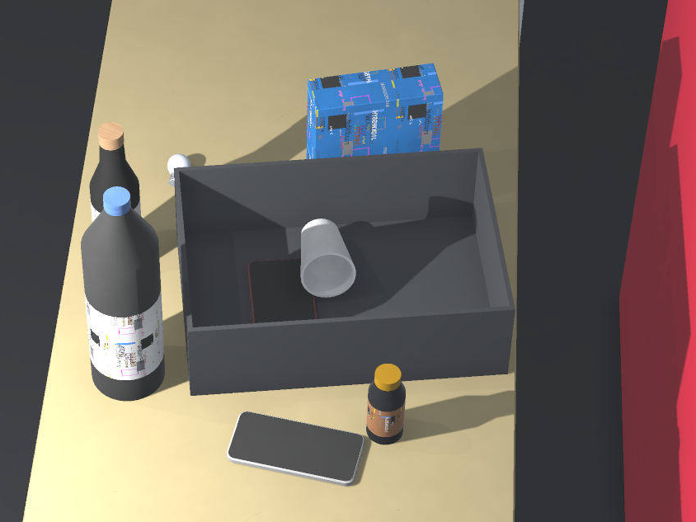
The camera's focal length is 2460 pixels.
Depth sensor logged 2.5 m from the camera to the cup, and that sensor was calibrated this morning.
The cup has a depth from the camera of 2.5 m.
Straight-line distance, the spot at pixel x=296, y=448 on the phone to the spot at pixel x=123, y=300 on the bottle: 0.2 m.
